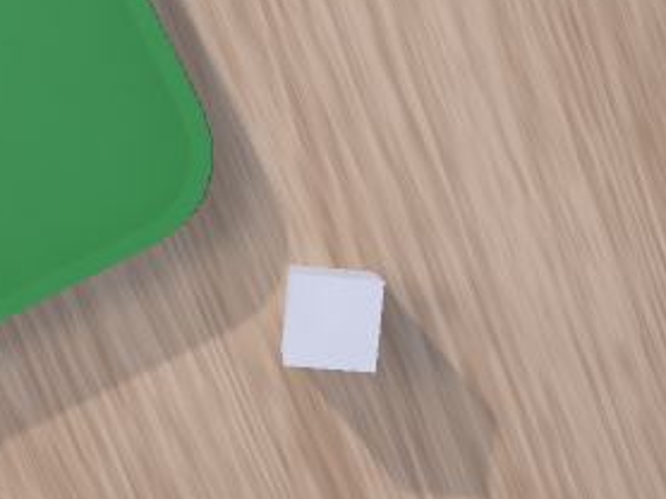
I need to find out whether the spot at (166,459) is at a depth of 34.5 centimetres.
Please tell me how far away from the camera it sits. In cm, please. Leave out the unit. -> 28.8
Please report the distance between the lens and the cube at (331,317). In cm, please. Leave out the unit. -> 26.2
